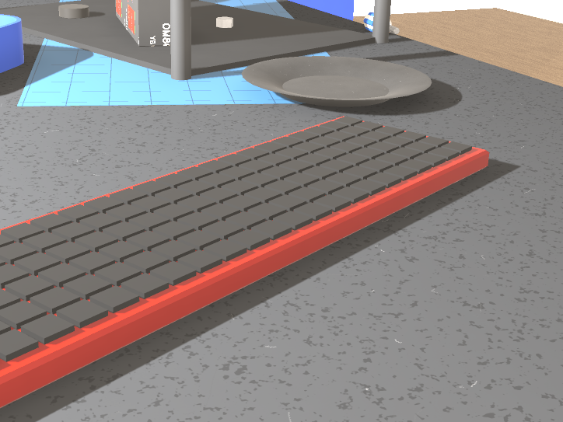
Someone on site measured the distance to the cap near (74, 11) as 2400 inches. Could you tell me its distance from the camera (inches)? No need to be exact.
It looks closer to 45 inches, so I'd double-check that 2400 inches.
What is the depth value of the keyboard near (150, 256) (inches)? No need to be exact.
18 inches
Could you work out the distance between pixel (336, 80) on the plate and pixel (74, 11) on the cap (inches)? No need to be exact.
16 inches
